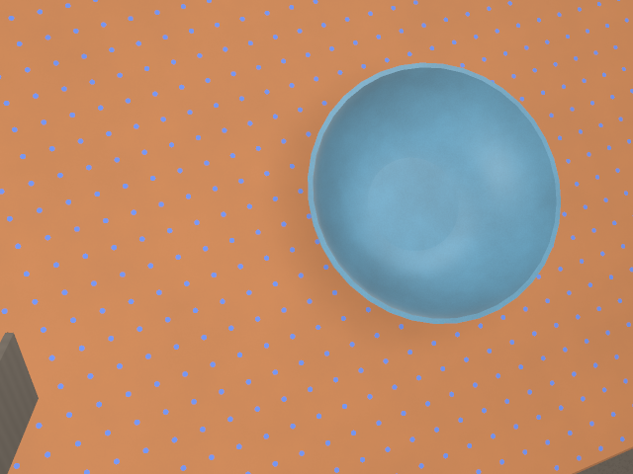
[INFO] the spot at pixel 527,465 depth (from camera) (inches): 16.6
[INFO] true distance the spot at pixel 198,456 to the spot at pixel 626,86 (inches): 15.4
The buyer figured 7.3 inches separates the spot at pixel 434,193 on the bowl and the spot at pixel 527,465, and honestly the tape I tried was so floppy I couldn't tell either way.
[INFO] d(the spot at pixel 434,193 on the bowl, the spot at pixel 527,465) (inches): 7.4
